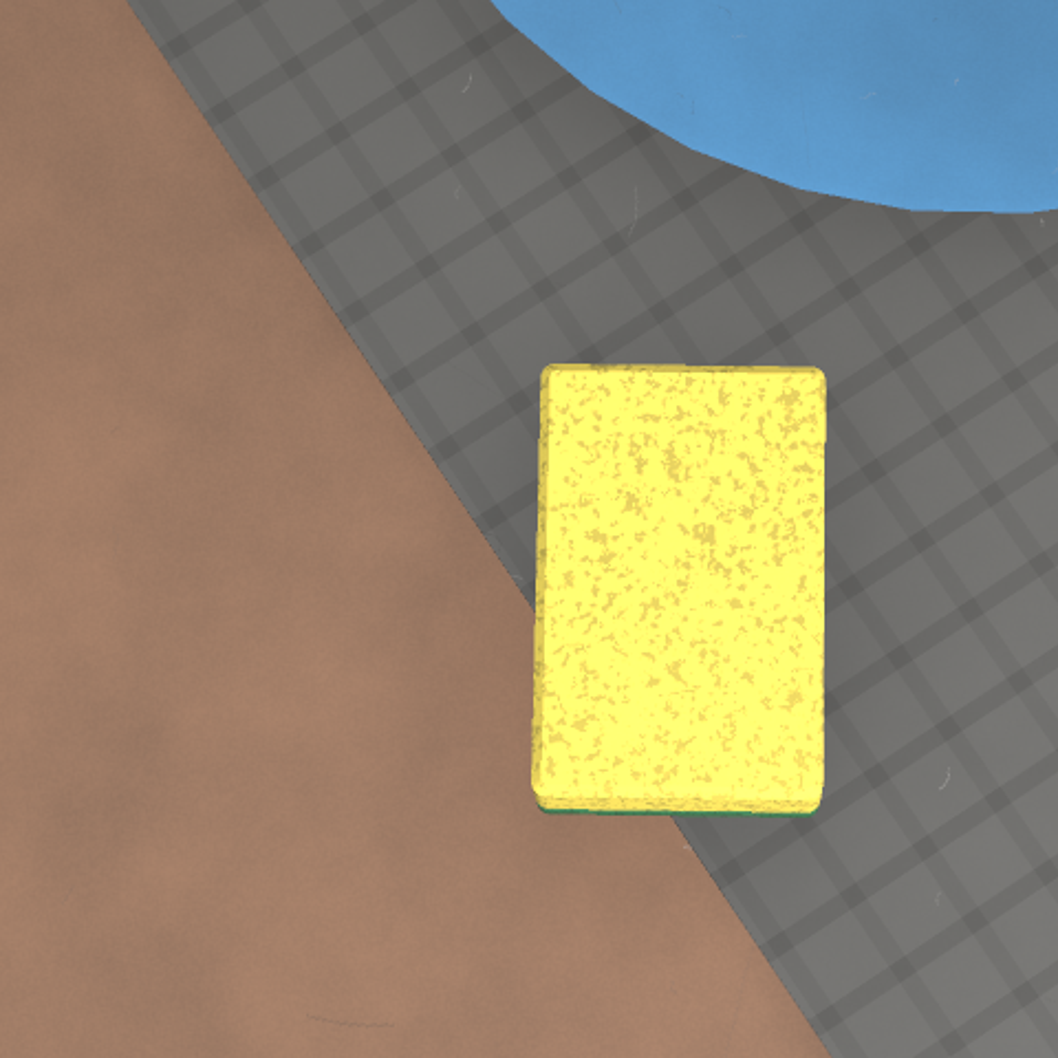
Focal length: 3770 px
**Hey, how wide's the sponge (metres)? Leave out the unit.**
0.056

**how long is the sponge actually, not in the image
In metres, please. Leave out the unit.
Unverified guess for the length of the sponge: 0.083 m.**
0.089

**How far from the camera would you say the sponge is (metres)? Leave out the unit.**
0.738

